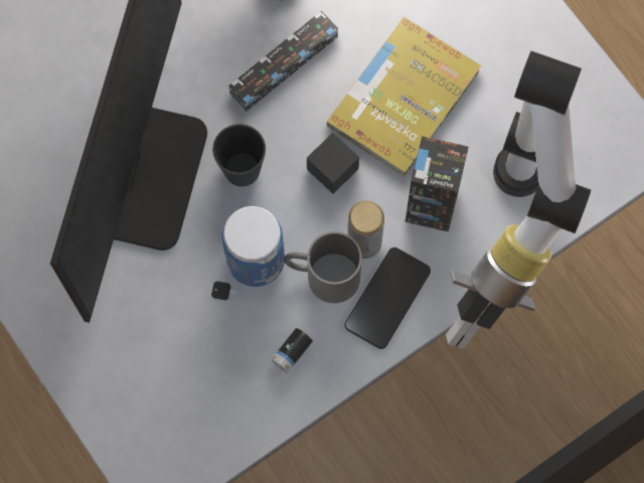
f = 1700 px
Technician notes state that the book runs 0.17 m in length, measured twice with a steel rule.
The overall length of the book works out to 0.17 m.
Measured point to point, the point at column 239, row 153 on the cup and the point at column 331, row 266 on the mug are 0.18 m apart.
